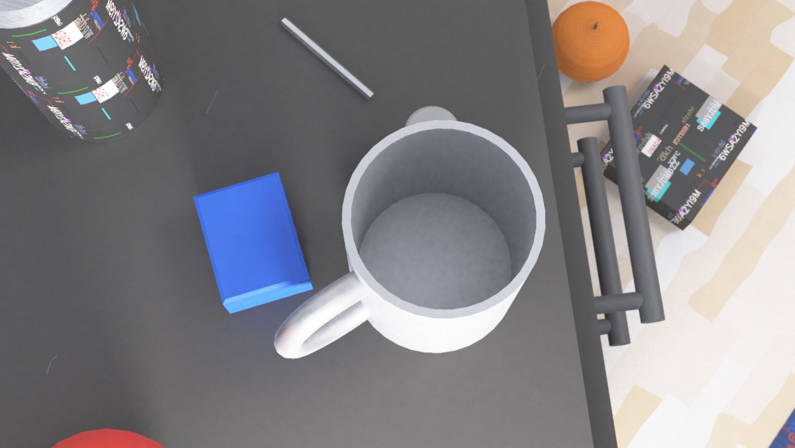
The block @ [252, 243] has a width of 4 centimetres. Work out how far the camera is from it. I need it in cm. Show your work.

Actual size ≈ 4.0 cm, as given
Edges: (209, 255), (295, 230)
Size in pixels = √((295 - 209)² + (255 - 230)²) = 90 px
Focal length ≈ 1260 px
Depth = focal length · actual size / size in pixels = 1260 · 4.0 / 90 = 56.0 cm
